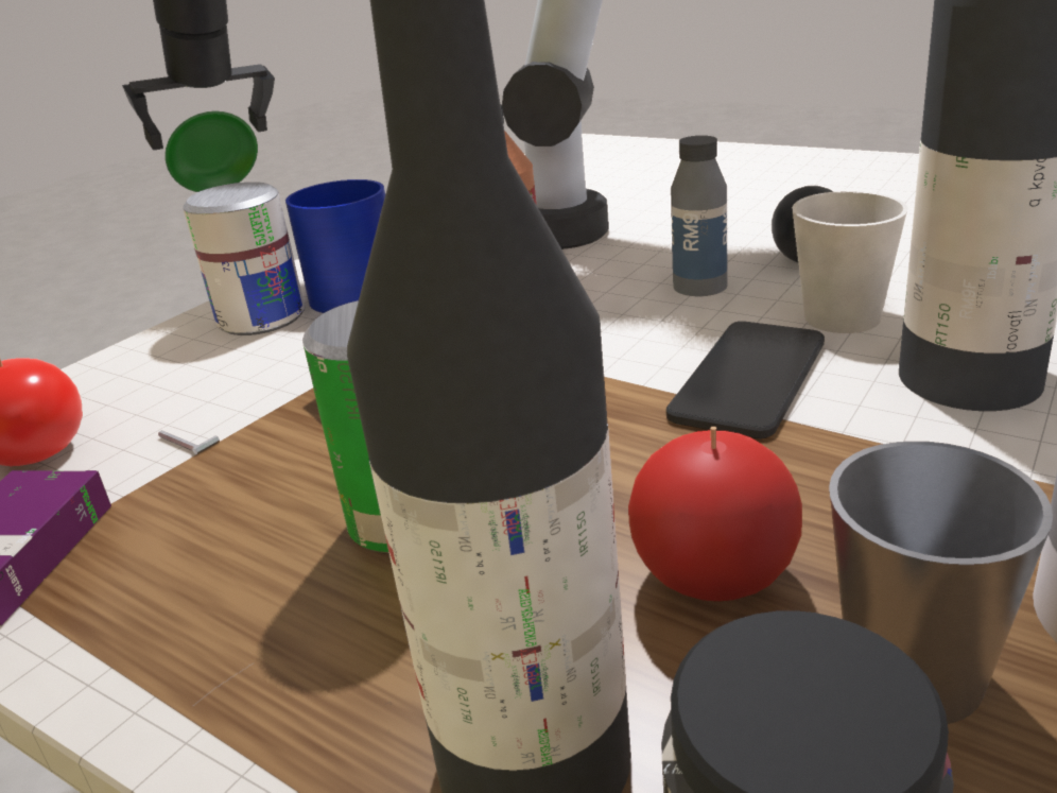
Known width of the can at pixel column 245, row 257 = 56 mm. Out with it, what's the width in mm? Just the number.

56

